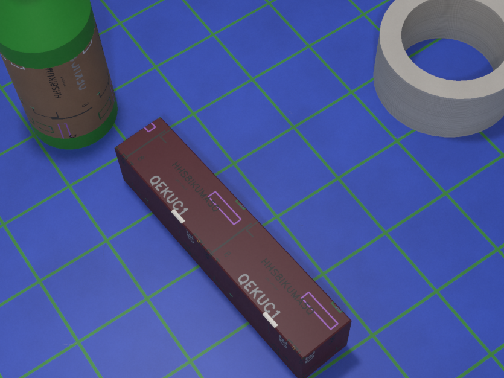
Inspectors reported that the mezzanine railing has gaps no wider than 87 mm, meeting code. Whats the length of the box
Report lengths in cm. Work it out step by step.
Depth: about 59.7 cm
Edge pixels: (135, 133), (331, 357)
Span in pixels = sqrt((331 - 135)^2 + (357 - 133)^2) = 298 px
Focal length: about 910 px
Real span = depth * span in pixels / focal length = 59.7 * 298 / 910 = 19.6 cm
